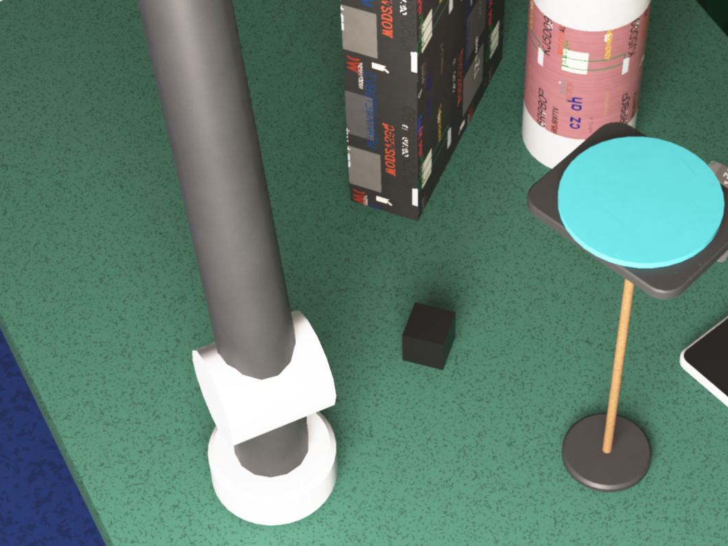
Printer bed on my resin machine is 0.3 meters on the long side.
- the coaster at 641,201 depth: 1.119 meters
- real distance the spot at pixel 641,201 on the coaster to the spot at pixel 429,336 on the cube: 0.285 meters
